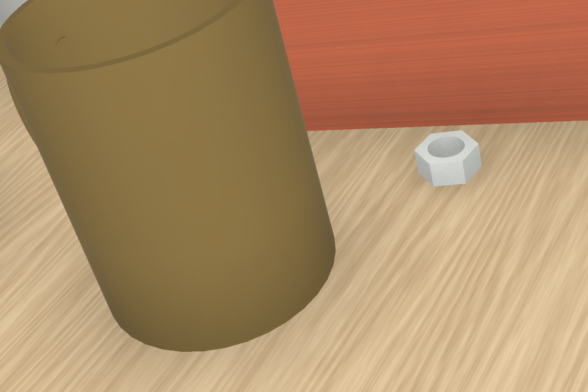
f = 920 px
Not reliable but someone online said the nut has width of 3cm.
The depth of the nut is 32cm.
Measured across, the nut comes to 2cm.
